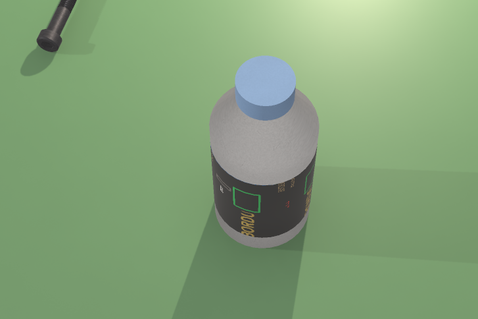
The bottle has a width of 5.6 centimeters.
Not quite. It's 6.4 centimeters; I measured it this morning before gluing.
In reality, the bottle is 6.4 centimeters wide.
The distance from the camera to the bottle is 53.3 centimeters.
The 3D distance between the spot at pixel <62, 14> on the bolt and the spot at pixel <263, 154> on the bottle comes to 26.2 centimeters.
